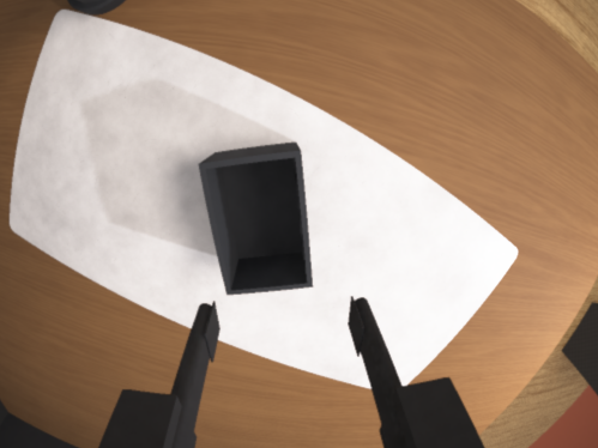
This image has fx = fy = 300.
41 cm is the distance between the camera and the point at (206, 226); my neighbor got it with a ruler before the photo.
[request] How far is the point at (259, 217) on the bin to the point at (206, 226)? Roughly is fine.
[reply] Roughly 8 cm
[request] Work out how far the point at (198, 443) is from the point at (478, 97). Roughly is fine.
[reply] Roughly 99 cm
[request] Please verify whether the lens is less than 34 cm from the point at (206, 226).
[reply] No
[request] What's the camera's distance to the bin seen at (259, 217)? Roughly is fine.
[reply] Roughly 41 cm
